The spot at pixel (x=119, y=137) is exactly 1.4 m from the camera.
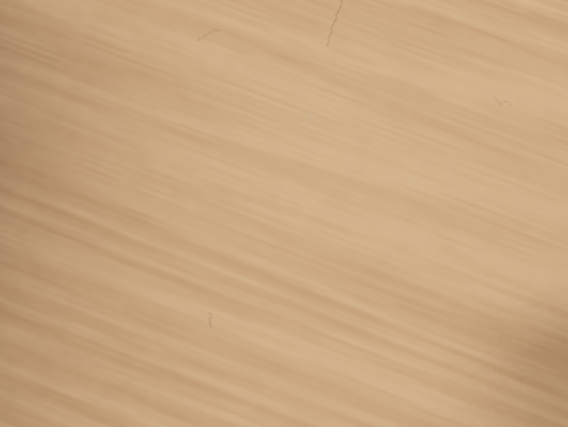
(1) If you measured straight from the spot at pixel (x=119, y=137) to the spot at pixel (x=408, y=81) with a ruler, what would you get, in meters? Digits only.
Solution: 0.1
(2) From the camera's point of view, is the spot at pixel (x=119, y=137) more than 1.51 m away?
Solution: nope
